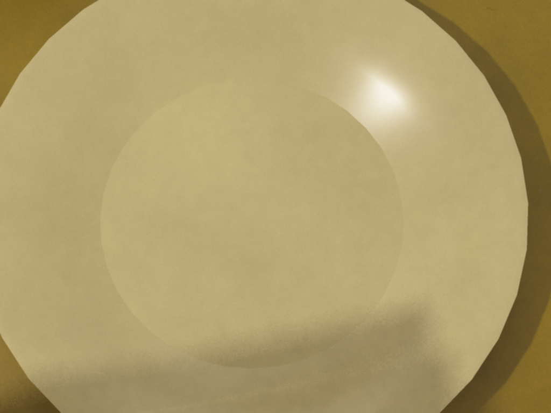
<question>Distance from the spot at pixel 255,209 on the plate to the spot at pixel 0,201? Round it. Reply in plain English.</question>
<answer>Somewhere around 9 cm.</answer>
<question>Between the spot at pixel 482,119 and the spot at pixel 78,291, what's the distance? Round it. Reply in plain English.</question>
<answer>16 cm or so.</answer>
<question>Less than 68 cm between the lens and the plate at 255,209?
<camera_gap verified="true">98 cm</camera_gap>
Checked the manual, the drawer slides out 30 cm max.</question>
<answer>Nope.</answer>
